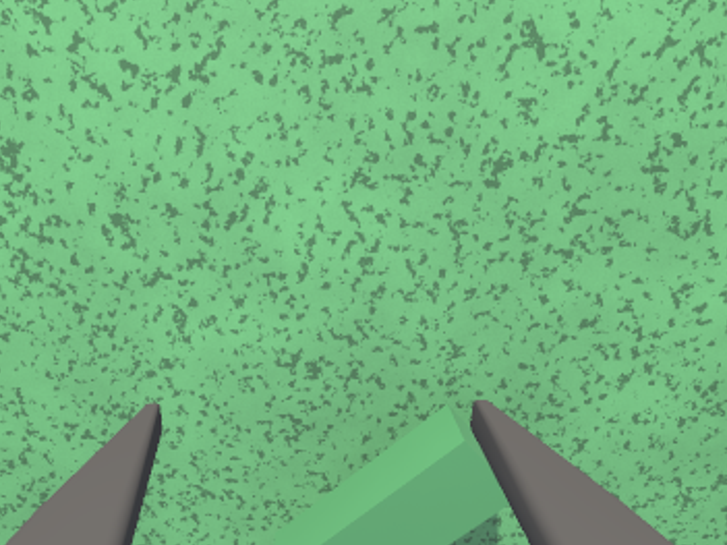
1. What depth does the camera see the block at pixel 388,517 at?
0.277 m
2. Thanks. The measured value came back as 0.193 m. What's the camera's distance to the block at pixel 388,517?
0.193 m
